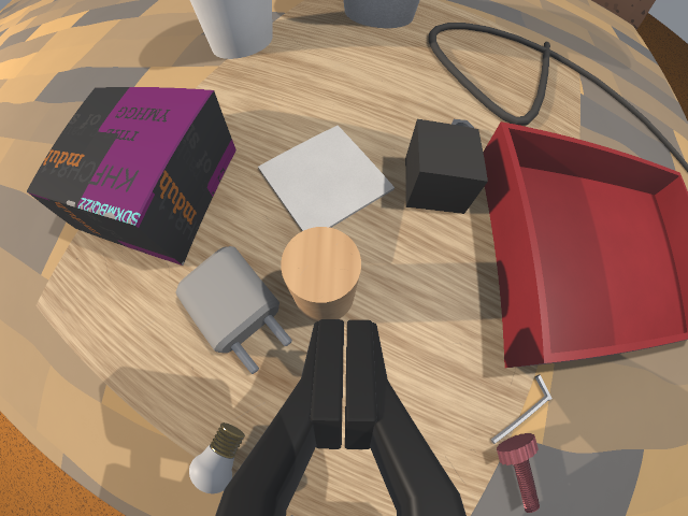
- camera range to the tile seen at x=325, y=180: 0.175 m
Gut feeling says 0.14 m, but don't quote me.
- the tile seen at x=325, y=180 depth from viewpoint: 0.175 m
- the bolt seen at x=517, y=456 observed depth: 0.114 m
